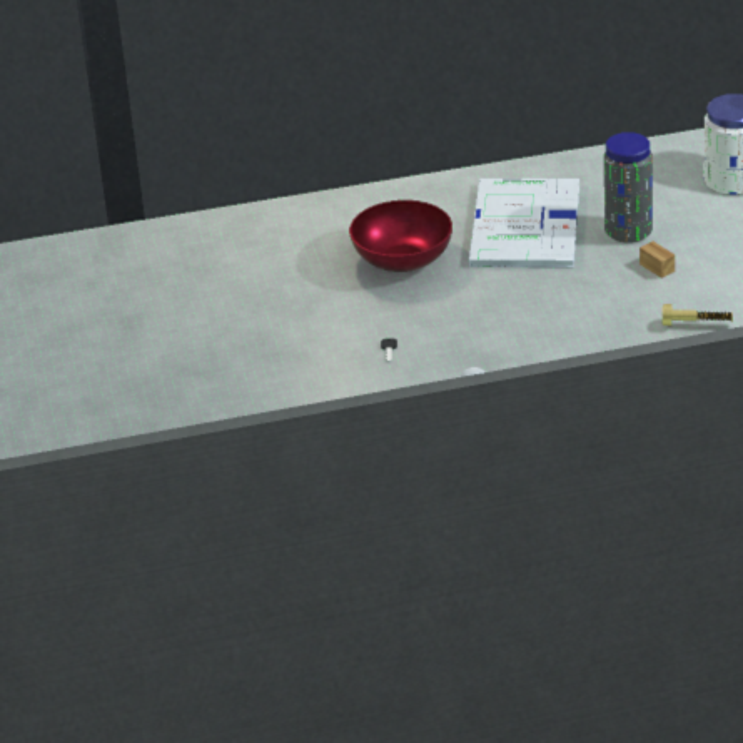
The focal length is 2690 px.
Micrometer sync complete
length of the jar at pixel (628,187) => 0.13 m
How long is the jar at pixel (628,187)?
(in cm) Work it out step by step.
True size ~ 13.0 cm (your figure)
There's nothing to calculate: the length is 13.0 cm.
